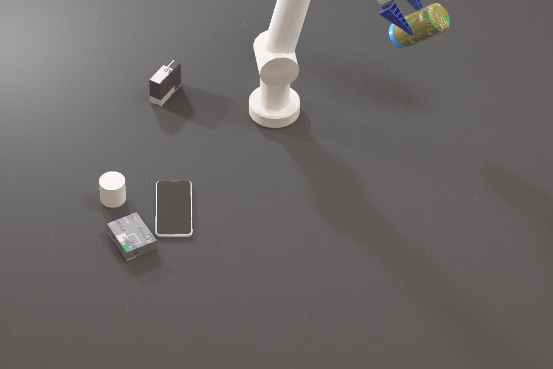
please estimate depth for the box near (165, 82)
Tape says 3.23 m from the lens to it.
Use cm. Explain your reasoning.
Distance from the camera ≈ 323.0 cm (given)
Answer: 323.0 cm
